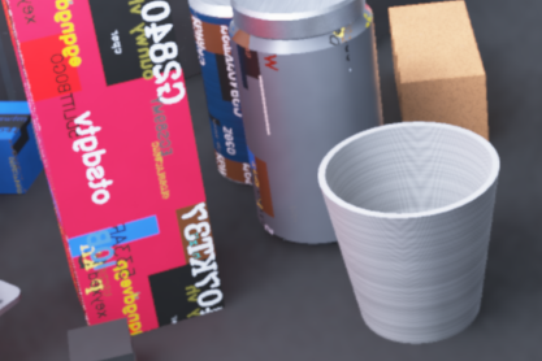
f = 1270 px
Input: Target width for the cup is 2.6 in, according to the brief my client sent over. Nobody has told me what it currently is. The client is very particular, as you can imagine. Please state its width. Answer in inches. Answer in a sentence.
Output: The span of the cup from edge to edge is 2.9 in.
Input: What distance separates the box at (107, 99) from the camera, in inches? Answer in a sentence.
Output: In camera coordinates, the box at (107, 99) has a depth of 23.8 in.
